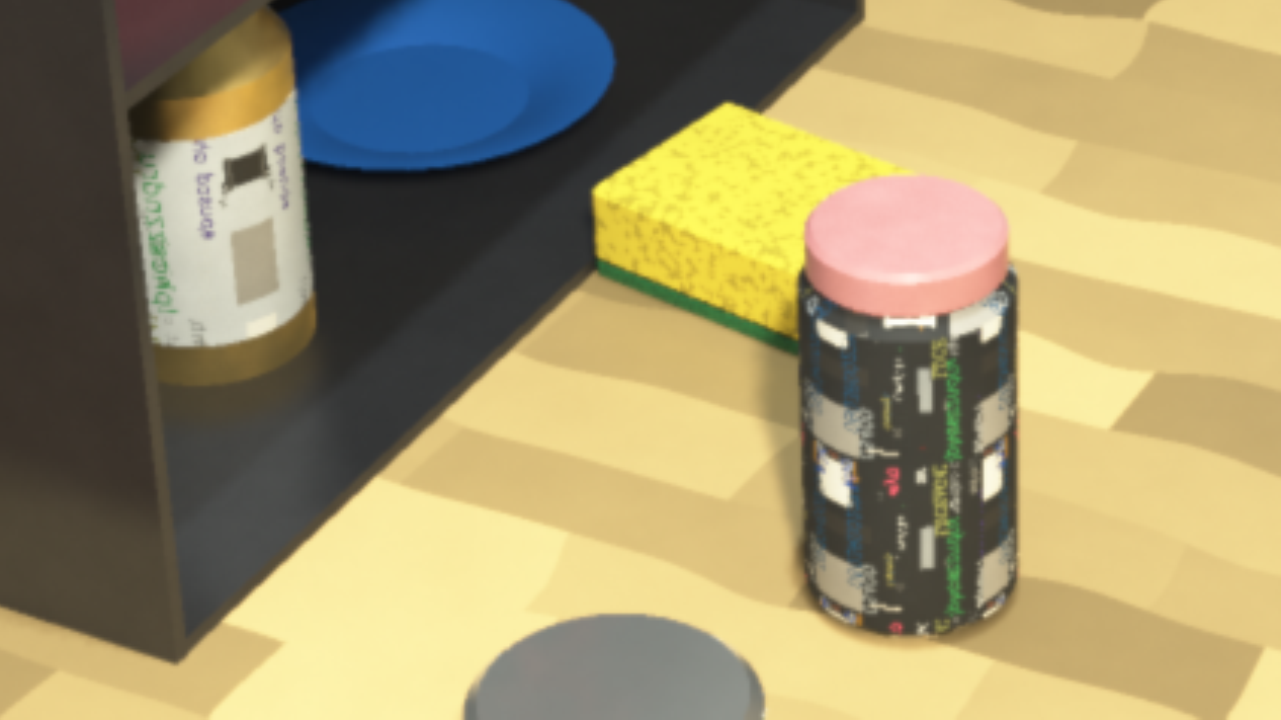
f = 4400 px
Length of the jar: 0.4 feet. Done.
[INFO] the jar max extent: 0.4 feet.
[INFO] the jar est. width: 0.2 feet.
